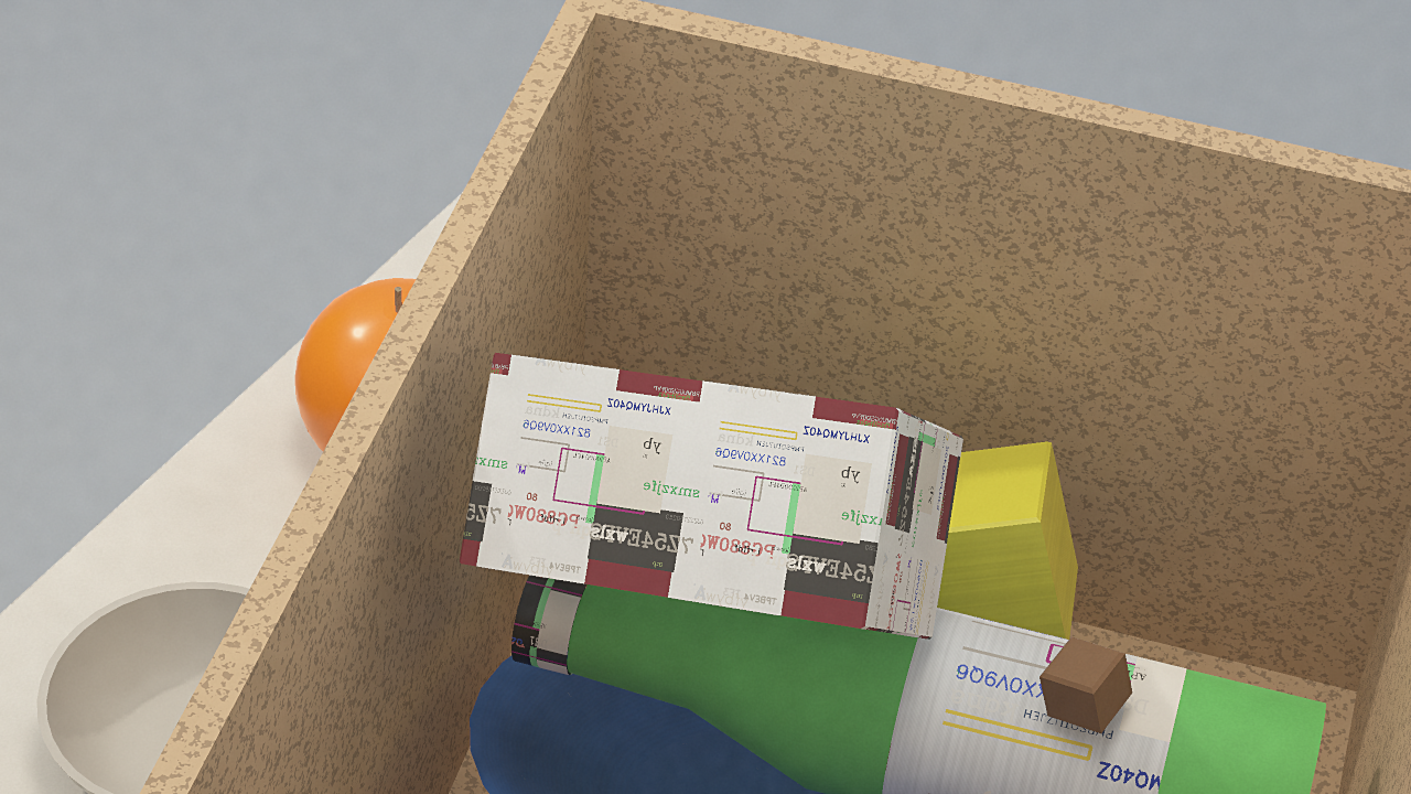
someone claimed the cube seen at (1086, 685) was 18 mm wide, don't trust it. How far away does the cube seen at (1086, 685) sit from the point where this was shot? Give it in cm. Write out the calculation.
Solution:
True size ≈ 2.5 cm
Edge pixels: (1044, 670), (1128, 698)
Apparent size = √((1128 - 1044)² + (698 - 670)²) = 89 px
Focal length ≈ 3070 px
Distance from the camera = focal length × true size / apparent size = 3070 × 2.5 / 89 = 86.2 cm
